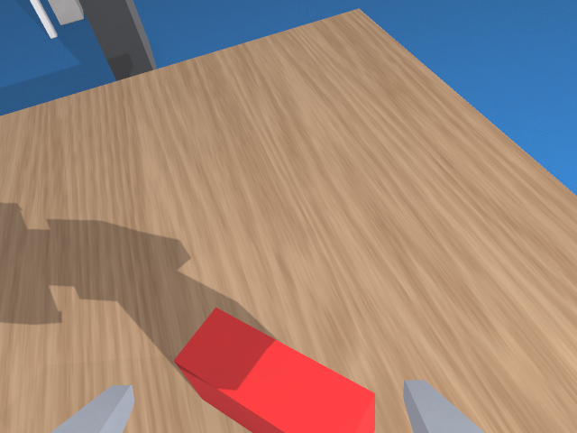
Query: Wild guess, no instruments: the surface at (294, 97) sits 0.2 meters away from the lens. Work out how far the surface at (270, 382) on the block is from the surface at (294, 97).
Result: About 0.26 meters
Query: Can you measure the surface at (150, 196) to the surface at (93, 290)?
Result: About 0.078 meters
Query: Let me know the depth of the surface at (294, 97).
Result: About 0.379 meters
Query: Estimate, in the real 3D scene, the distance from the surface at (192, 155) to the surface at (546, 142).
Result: About 1.319 meters
